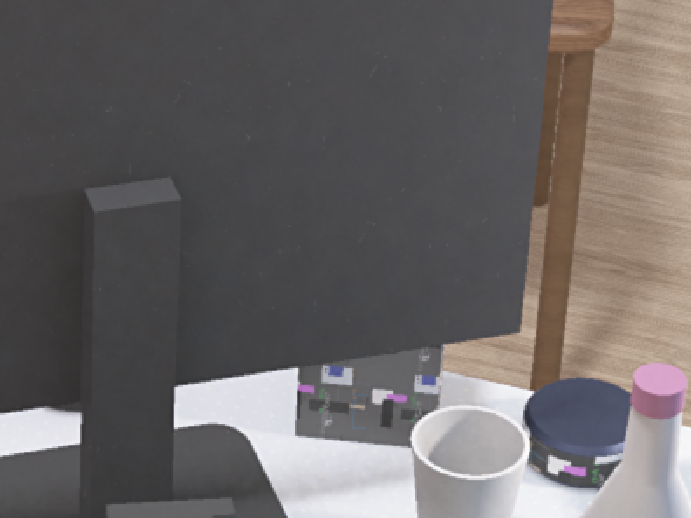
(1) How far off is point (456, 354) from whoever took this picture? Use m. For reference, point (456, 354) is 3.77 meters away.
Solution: 3.77 meters.
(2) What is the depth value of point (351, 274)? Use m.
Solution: 2.38 meters.
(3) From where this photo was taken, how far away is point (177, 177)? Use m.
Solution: 2.29 meters.
